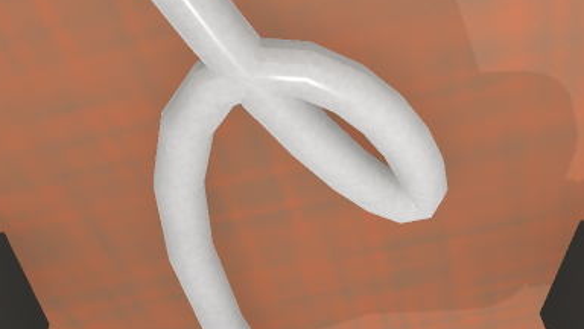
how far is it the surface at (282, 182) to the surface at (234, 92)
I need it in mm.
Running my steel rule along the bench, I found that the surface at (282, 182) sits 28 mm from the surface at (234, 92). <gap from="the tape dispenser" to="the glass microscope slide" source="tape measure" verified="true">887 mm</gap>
28 mm.
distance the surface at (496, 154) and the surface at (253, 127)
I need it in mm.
45 mm.
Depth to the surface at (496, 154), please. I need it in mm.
107 mm.
